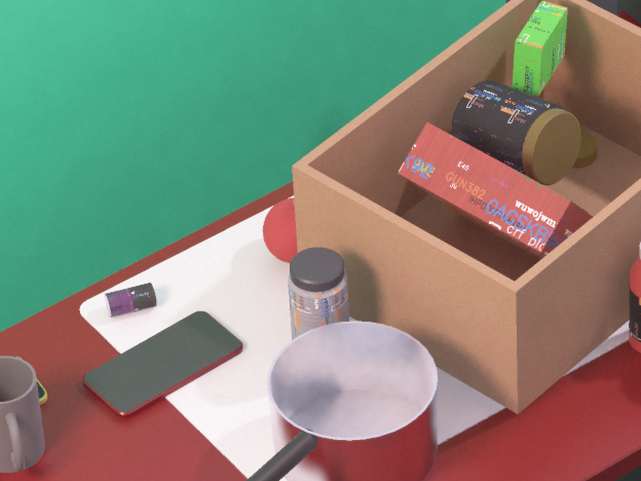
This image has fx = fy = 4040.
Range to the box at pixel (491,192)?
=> roughly 4.15 metres
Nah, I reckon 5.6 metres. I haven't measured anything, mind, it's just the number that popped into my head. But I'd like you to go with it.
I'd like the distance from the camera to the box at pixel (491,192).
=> roughly 4.15 metres
